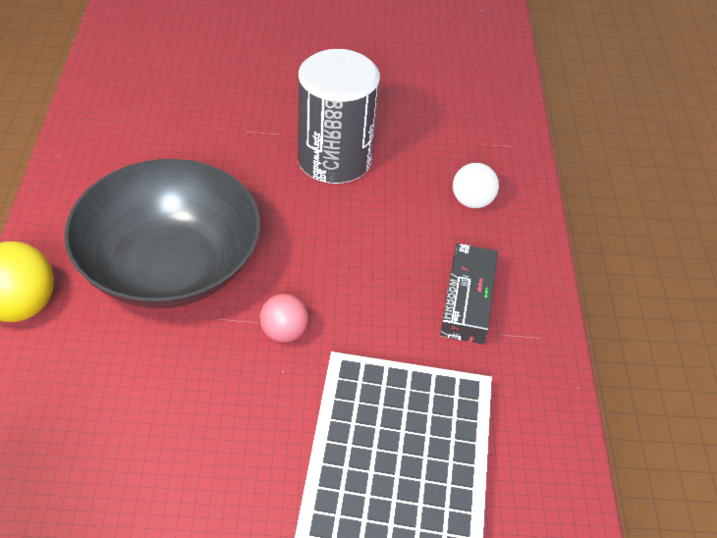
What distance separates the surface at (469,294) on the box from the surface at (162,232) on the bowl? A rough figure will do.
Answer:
I get 28 centimeters.
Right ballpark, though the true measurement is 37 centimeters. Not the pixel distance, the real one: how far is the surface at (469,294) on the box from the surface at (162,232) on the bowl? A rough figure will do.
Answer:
I get 37 centimeters.
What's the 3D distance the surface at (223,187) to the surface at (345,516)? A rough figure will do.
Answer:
Straight line: 42 centimeters.
